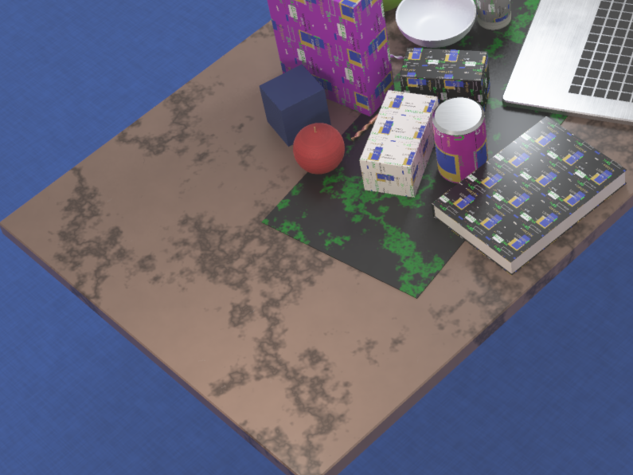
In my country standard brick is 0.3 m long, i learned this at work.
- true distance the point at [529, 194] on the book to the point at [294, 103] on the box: 0.4 m
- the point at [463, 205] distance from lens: 2.2 m
